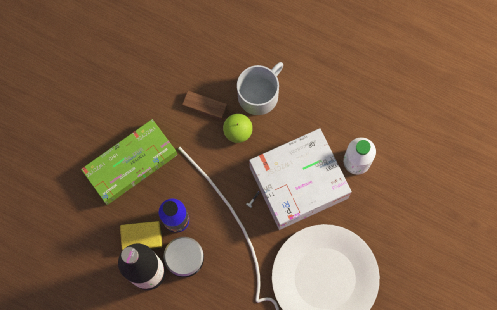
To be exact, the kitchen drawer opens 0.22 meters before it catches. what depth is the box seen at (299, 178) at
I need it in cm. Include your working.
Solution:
True size ≈ 17.3 cm
Endpoints: (262, 195), (336, 162)
Apparent size = √((336 − 262)² + (195 − 162)²) = 81 px
Focal length ≈ 940 px
Depth = focal length × true size / apparent size = 940 × 17.3 / 81 = 200.8 cm
